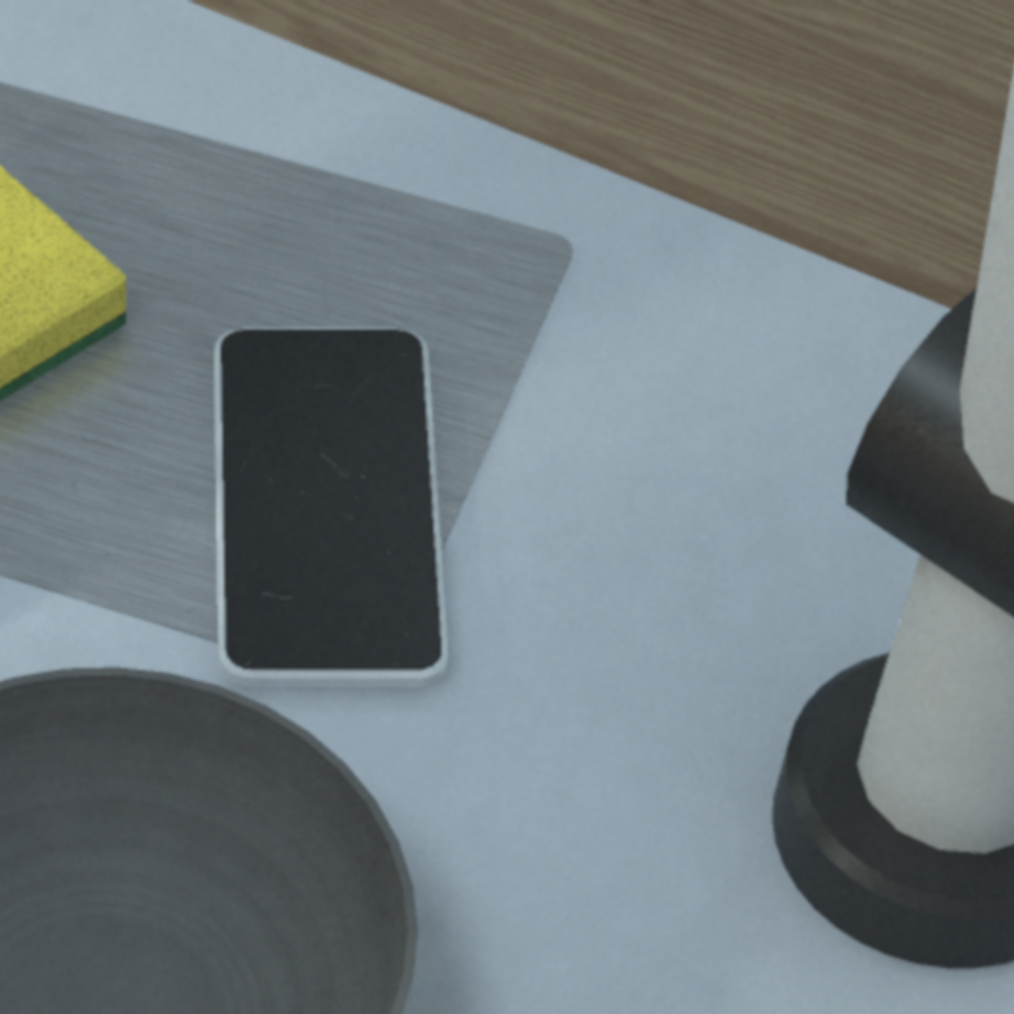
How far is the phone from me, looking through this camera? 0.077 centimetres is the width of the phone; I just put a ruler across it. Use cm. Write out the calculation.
0.077 centimetres can't be right, so I'll go by the picture.
True size ≈ 7.3 cm
Edges: (216, 510), (436, 507)
Size in the image = √((436 − 216)² + (510 − 507)²) = 220 px
Focal length ≈ 3290 px
Distance = focal length × true size ÷ size in the image = 3290 × 7.3 ÷ 220 = 109.2 cm
